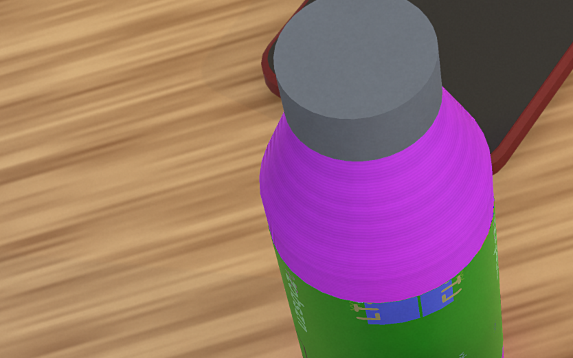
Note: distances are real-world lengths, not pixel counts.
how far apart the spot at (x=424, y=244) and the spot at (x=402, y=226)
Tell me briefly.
~7 mm

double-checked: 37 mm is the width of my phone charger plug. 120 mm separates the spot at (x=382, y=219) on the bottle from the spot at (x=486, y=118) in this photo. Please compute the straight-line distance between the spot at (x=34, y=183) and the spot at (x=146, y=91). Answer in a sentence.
I get 39 mm.

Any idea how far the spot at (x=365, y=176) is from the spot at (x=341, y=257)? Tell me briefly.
19 mm

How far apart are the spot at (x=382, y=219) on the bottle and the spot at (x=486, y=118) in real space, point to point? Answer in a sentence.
You said it's 120 mm.

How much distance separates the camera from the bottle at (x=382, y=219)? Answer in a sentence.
That's 307 mm.

